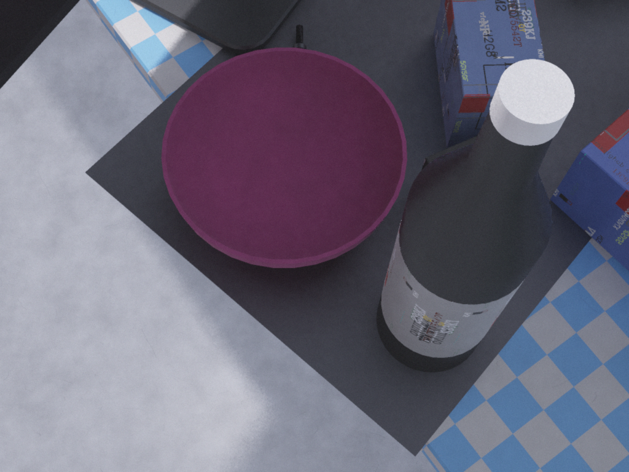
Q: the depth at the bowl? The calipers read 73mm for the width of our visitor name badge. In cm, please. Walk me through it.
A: Physical span ≈ 17.1 cm
Edge pixels: (161, 157), (406, 157)
Apparent span = 406 - 161 = 245 px
Focal length ≈ 850 px
Distance from the camera = focal length · physical span / apparent span = 850 · 17.1 / 245 = 59.3 cm
